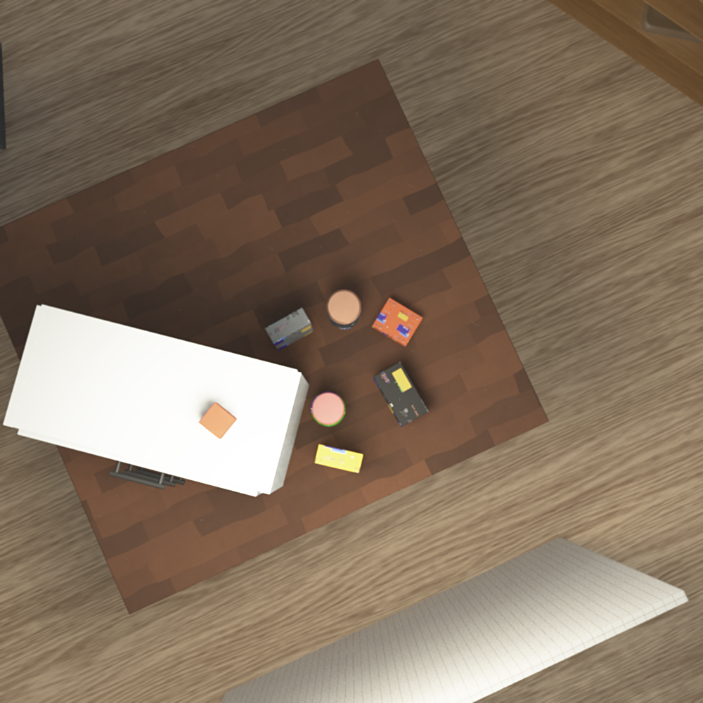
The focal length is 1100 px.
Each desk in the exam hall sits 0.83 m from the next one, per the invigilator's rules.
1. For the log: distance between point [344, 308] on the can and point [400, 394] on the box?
About 0.22 m.
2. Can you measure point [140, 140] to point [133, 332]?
About 1.32 m.
